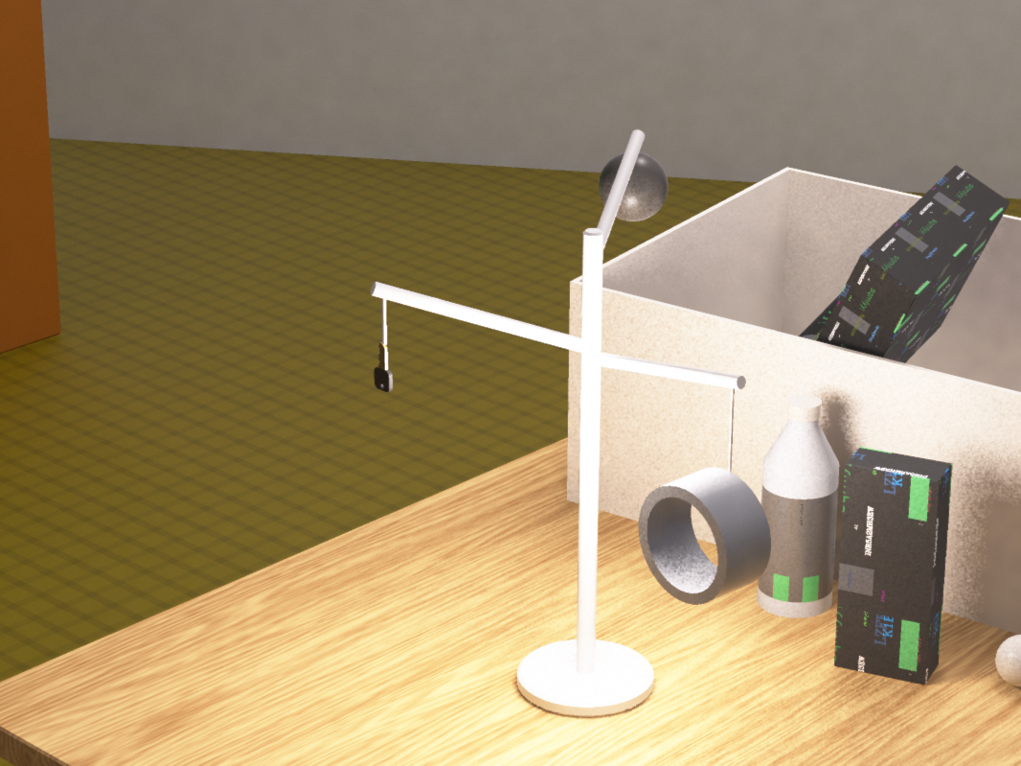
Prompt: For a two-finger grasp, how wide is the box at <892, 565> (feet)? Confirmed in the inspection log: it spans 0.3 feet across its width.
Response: 0.3 feet

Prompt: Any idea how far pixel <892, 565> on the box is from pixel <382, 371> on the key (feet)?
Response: roughly 1.6 feet

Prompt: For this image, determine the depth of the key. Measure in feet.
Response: roughly 7.8 feet

